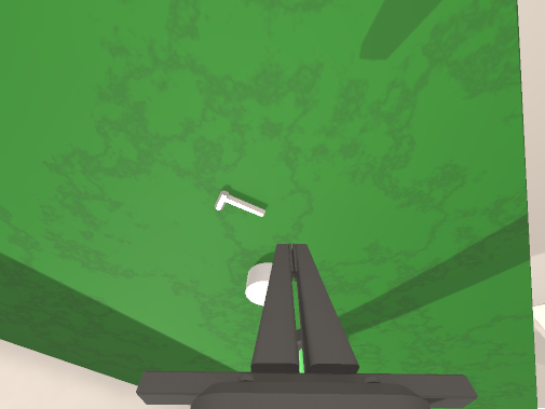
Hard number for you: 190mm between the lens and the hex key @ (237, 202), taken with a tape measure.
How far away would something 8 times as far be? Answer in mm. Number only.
1520
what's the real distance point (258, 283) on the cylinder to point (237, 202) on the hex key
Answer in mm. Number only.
93
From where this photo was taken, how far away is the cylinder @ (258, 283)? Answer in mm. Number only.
230
